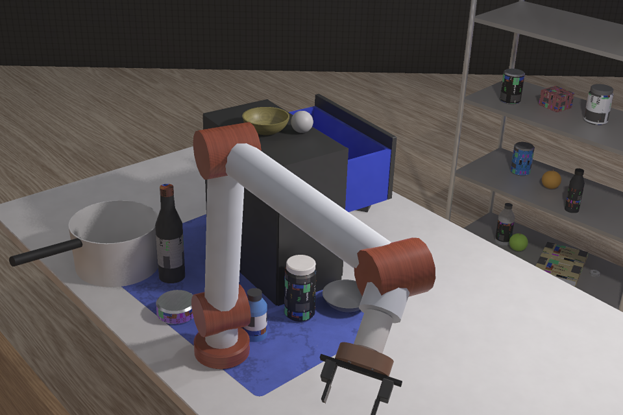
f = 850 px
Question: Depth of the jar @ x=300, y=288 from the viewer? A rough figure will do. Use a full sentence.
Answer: The jar @ x=300, y=288 sits 6 feet from the camera.

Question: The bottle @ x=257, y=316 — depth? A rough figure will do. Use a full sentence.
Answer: The range from the camera to the bottle @ x=257, y=316 is 6 feet.

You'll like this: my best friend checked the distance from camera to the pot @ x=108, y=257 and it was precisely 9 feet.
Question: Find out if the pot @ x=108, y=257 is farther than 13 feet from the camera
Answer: Nope.

